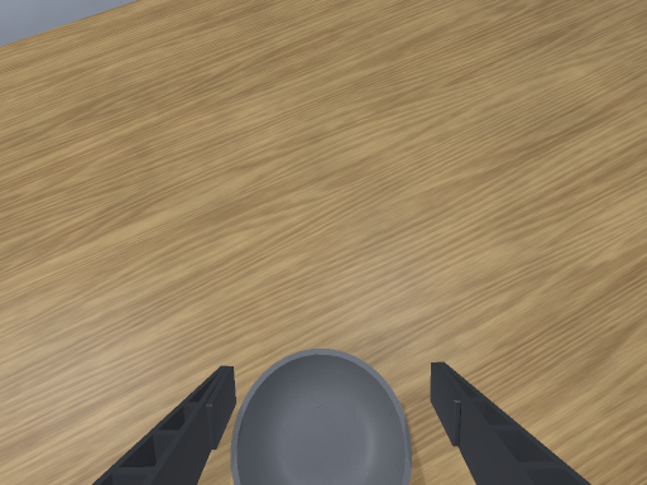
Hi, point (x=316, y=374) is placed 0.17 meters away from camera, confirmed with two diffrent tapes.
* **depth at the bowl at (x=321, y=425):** 0.164 meters
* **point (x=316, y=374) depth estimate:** 0.17 meters
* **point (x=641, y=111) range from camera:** 0.241 meters
